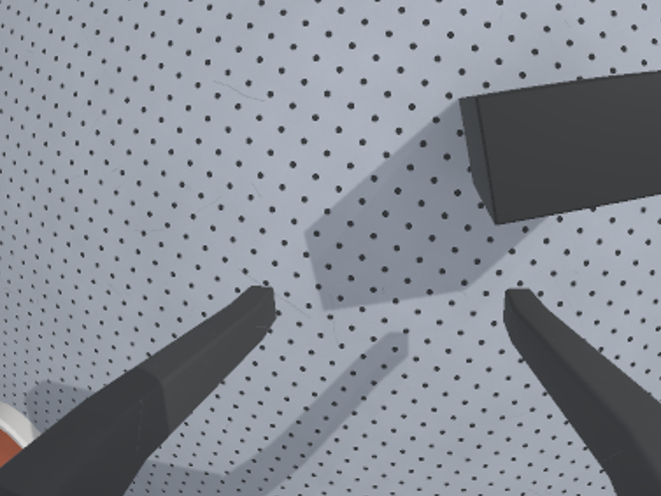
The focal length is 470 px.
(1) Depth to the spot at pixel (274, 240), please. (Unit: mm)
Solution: It's 216 millimeters away.
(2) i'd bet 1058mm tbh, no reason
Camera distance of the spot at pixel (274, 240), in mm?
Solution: It's 216 millimeters away.
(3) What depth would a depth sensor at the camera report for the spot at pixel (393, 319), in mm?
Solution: About 217 millimeters from the camera.
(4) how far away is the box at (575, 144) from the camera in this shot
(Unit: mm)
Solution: That's 114 millimeters.
